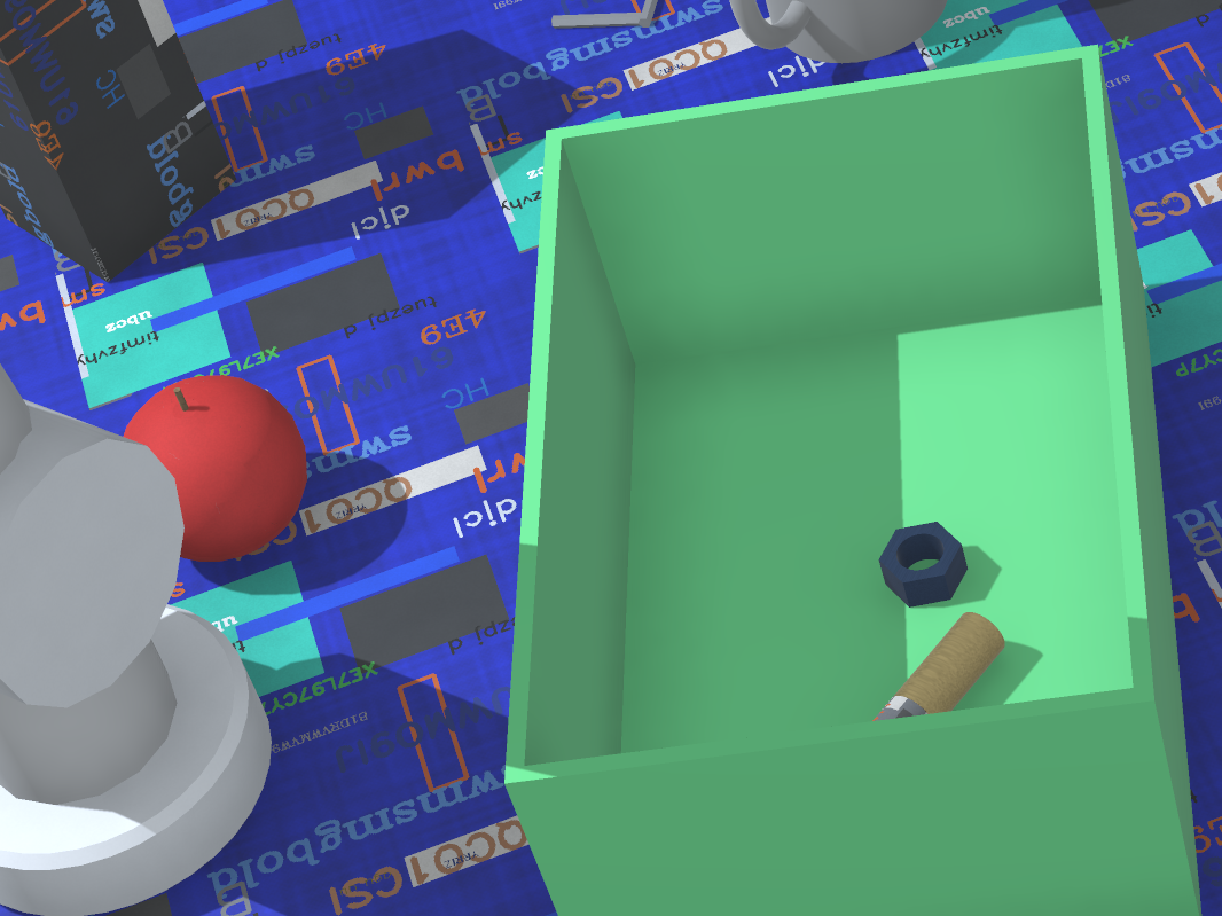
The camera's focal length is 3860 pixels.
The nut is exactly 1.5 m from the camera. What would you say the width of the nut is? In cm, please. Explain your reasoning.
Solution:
Distance from the camera = 150.0 cm, as given
Opposite edges: (883, 572), (964, 556)
Size in pixels = √((964 - 883)² + (572 - 556)²) = 83 px
Physical size = distance from the camera × size in pixels / focal length = 150.0 × 83 / 3860 = 3.2 cm
